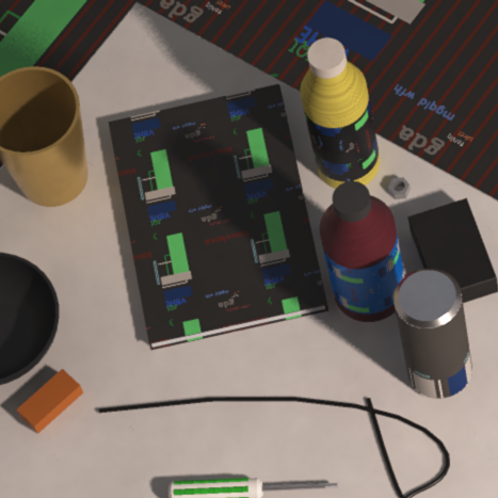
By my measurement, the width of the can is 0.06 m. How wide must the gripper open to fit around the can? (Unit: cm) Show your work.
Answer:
Real size = 6.0 cm (from the question)
Answer: 6.0 cm
